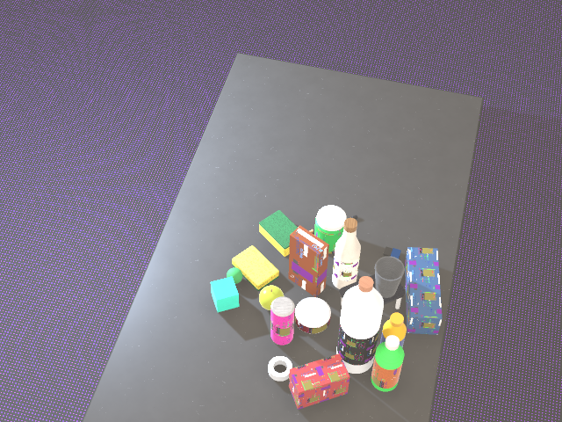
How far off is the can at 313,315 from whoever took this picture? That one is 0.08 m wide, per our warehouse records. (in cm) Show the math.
Real size = 8.0 cm, as given
Endpoints: (295, 315), (330, 315)
Size in the image = 330 - 295 = 35 px
Focal length ≈ 910 px
Distance from the camera = focal length · real size / size in the image = 910 · 8.0 / 35 = 208.0 cm
